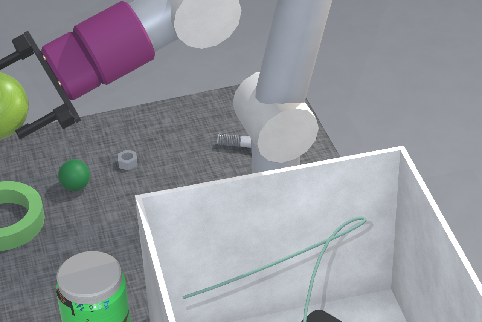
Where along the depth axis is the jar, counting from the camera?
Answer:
The depth is 128 cm.
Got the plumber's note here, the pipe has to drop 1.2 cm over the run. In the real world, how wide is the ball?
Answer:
About 4 cm.
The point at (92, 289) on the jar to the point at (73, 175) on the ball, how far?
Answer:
About 33 cm apart.
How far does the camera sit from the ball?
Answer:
158 cm or so.
